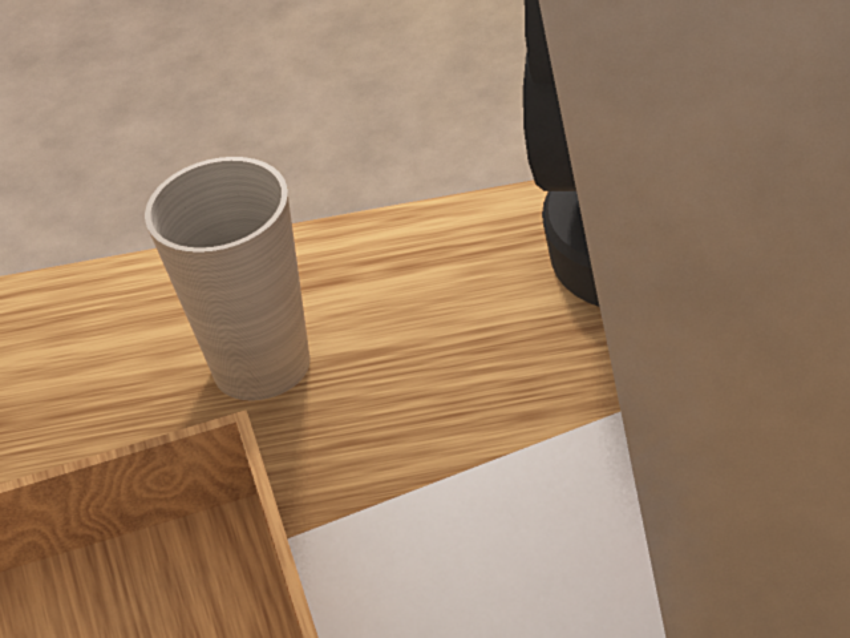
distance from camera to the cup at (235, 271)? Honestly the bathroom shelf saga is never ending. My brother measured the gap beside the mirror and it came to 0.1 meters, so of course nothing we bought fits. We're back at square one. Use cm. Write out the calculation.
Real span ≈ 6.4 cm
Endpoints: (180, 303), (295, 253)
Span in the image = √((295 - 180)² + (303 - 253)²) = 125 px
Focal length ≈ 3830 px
Distance from the camera = focal length · real span / span in the image = 3830 · 6.4 / 125 = 196.1 cm
